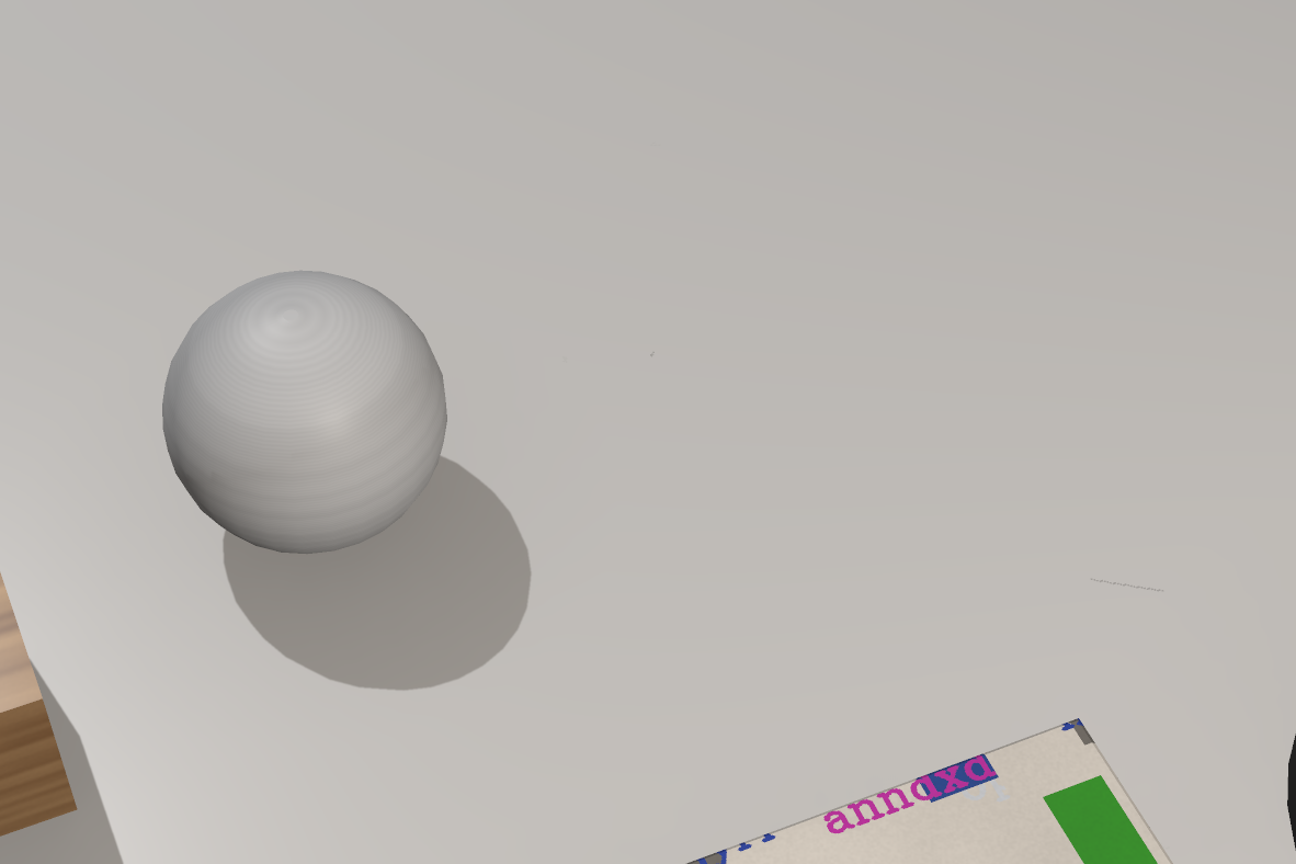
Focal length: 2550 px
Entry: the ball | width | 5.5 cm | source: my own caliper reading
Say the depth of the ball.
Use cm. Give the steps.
Real span ≈ 5.5 cm (given)
Endpoints: (162, 412), (446, 412)
Span in the image = 446 − 162 = 284 px
Distance from the camera = focal length × real span ÷ span in the image = 2550 × 5.5 ÷ 284 = 49.4 cm
